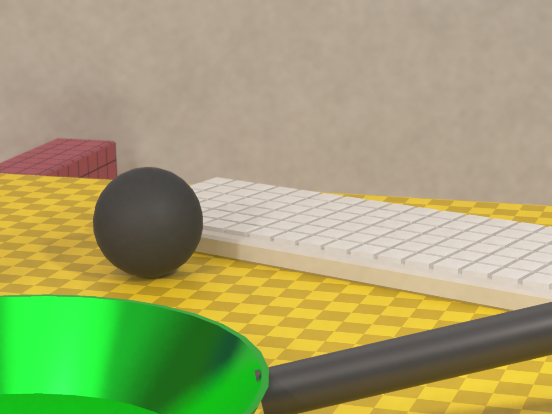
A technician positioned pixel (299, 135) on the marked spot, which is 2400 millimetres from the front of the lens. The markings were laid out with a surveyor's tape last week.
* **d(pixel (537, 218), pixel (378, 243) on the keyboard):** 130 millimetres
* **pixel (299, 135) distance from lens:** 2400 millimetres
